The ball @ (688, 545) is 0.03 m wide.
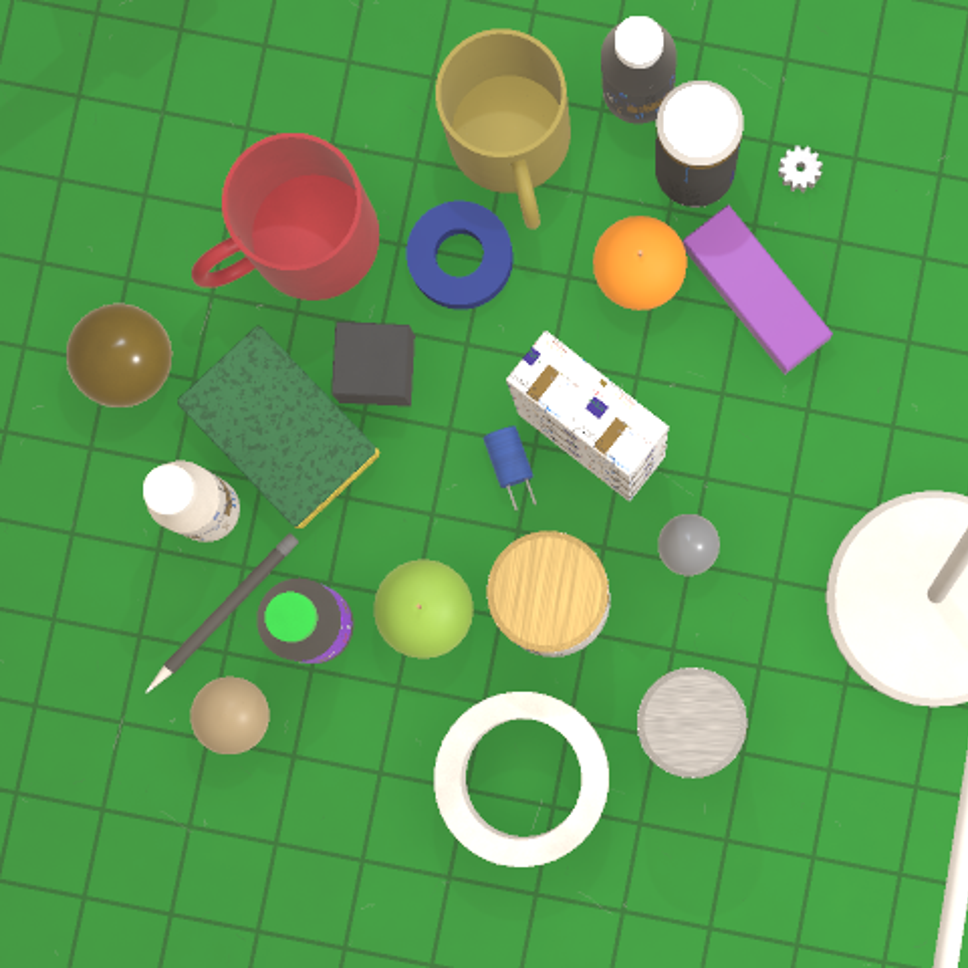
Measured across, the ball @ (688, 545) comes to 0.03 m.
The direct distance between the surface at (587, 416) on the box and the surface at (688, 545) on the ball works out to 0.13 m.
